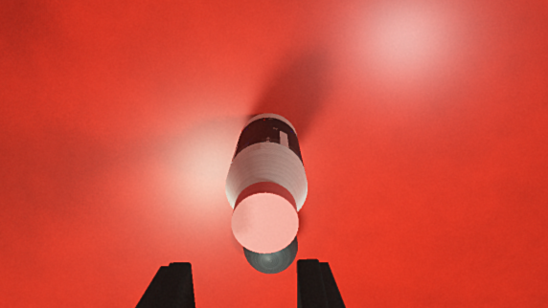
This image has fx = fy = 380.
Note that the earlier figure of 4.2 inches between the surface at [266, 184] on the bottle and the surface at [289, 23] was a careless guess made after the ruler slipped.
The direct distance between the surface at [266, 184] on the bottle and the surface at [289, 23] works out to 5.6 inches.
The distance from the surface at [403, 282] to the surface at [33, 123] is 13 inches.
